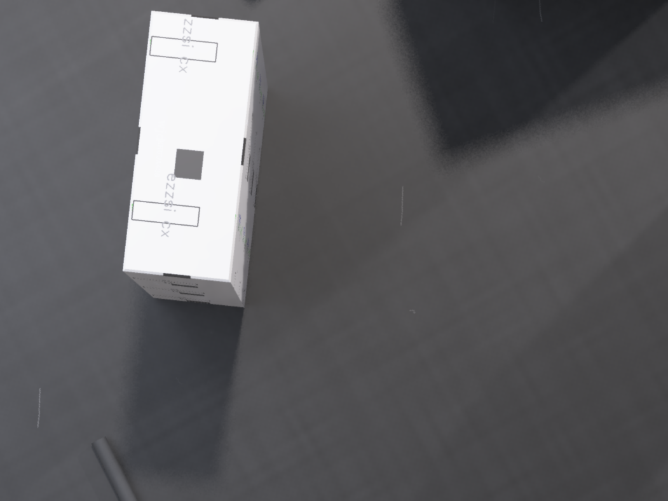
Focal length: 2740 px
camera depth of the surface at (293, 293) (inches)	42
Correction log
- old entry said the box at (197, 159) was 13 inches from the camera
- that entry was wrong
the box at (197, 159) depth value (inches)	35
